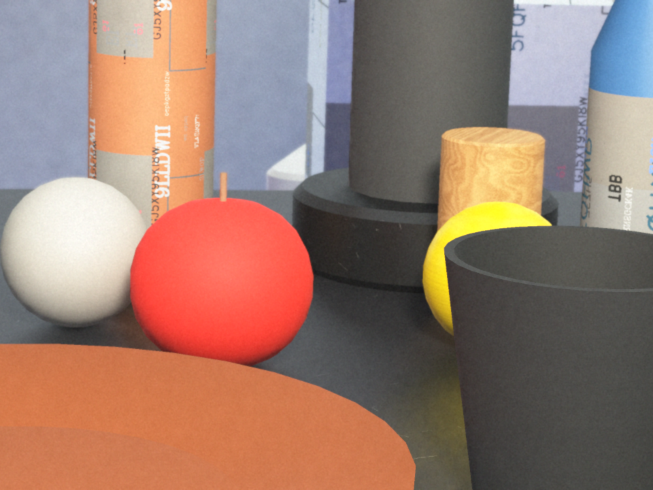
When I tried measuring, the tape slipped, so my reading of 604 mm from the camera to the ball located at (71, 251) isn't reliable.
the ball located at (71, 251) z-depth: 717 mm.
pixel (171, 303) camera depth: 670 mm.
